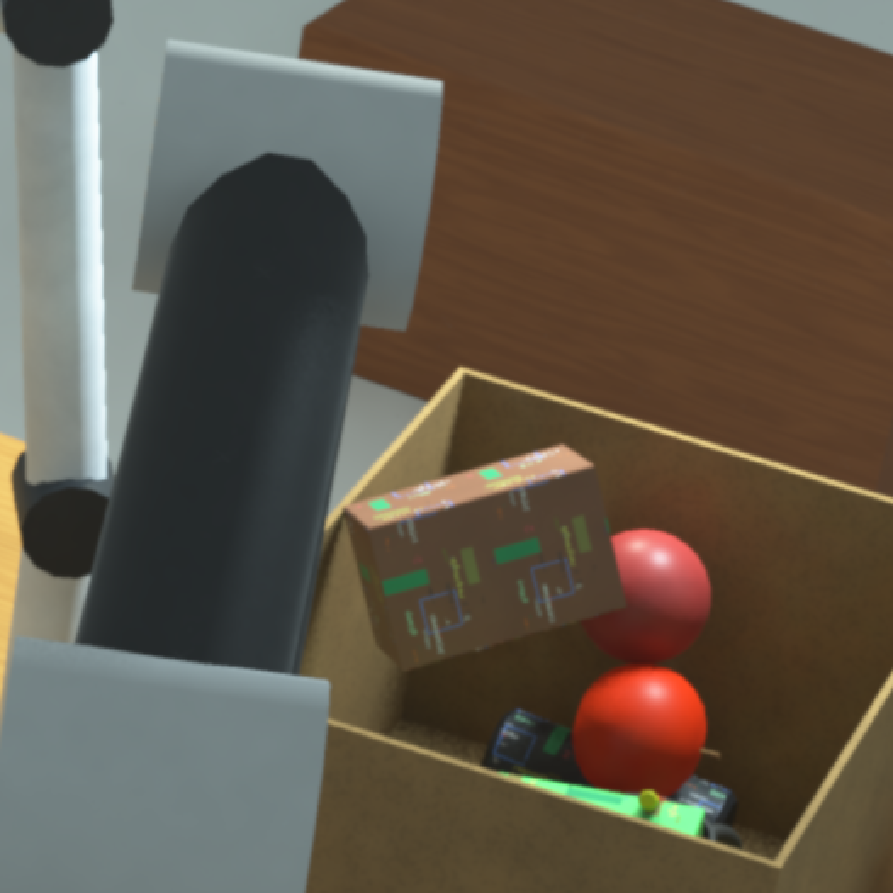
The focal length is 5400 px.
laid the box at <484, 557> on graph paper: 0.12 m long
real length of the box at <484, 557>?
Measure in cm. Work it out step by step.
True size ≈ 12.0 cm (from the question)
Answer: 12.0 cm
